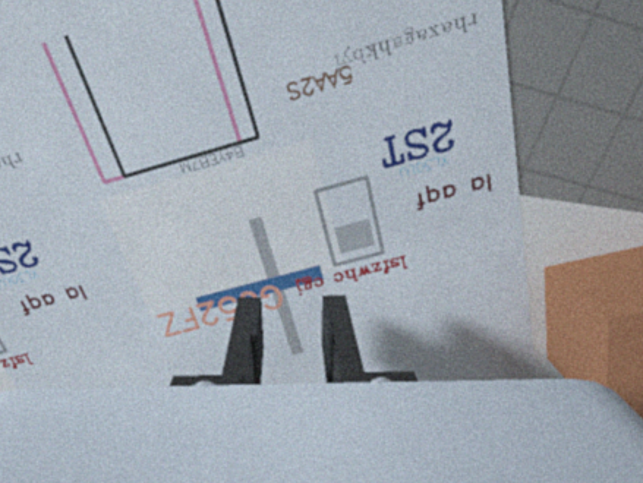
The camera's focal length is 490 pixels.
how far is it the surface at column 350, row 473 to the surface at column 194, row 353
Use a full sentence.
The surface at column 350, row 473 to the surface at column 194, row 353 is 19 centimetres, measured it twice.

The Euclidean distance from the surface at column 350, row 473 to the surface at column 194, row 353 measures 19 centimetres.

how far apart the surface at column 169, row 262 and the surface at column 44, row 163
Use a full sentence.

The surface at column 169, row 262 and the surface at column 44, row 163 are 7 centimetres apart.

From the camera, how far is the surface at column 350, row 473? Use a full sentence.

The distance between the lens and the surface at column 350, row 473 is 9 centimetres.

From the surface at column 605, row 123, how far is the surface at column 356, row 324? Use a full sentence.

In the real scene, the surface at column 605, row 123 and the surface at column 356, row 324 are separated by 15 centimetres, point to point.

